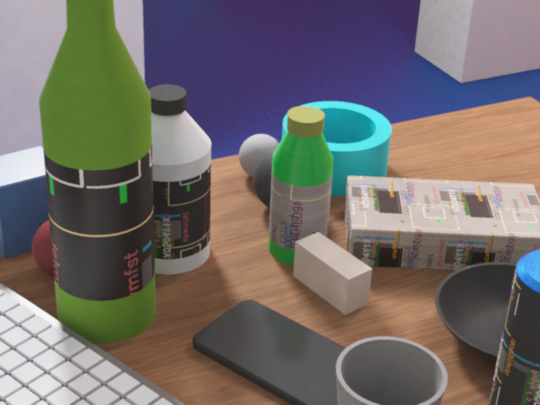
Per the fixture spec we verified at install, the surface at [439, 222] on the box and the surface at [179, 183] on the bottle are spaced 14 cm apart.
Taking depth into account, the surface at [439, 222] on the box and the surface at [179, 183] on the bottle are 14 cm apart.
